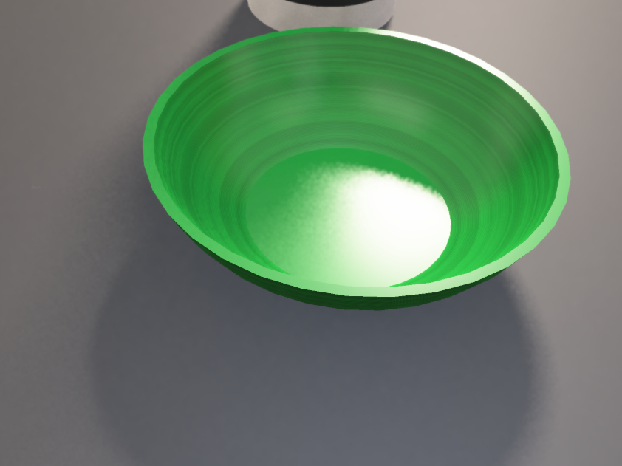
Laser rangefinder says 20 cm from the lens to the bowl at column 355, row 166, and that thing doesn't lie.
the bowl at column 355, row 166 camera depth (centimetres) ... 20
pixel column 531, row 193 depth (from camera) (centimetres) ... 17.3
